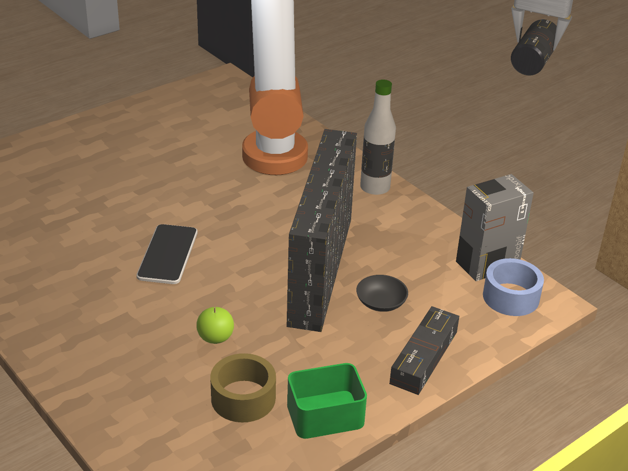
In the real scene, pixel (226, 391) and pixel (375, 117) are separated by 0.66m, point to point.
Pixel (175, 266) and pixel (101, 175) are 0.34m apart.
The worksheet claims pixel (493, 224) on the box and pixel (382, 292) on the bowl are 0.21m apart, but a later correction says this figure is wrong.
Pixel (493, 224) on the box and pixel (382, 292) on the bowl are 0.22m apart.
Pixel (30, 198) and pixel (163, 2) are 2.77m apart.
